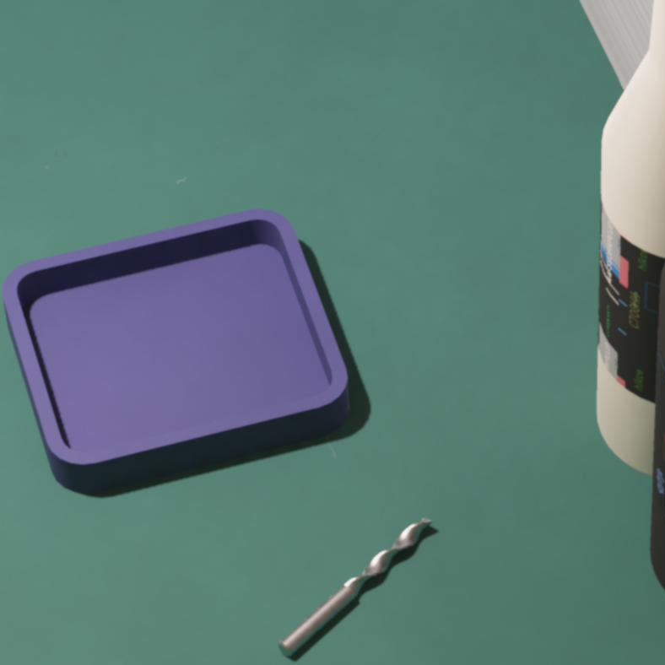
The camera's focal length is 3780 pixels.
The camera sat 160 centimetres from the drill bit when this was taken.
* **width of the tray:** 13 centimetres
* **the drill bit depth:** 160 centimetres
